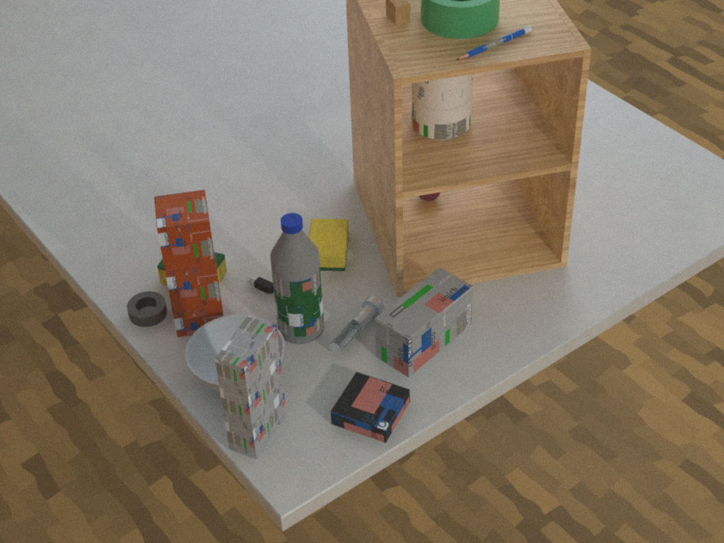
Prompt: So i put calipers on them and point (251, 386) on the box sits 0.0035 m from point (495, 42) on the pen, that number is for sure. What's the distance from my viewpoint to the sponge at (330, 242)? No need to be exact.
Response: 1.9 m

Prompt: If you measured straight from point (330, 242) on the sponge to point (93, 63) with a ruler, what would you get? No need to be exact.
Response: 0.8 m

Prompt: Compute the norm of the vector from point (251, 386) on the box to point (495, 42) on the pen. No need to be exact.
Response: I think there's been a mix-up: it looks like 0.6 m, not 0.0035 m.

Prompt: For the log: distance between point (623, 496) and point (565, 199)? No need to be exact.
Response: 1 m

